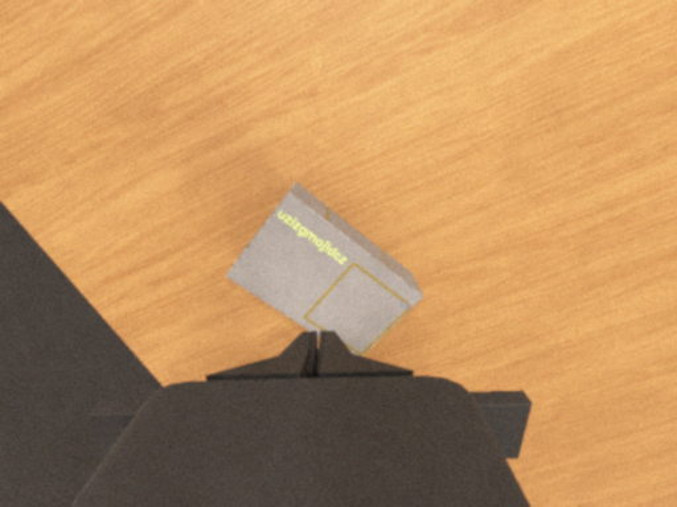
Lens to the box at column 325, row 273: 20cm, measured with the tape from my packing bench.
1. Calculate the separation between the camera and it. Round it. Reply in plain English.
It's 20cm, as stated.
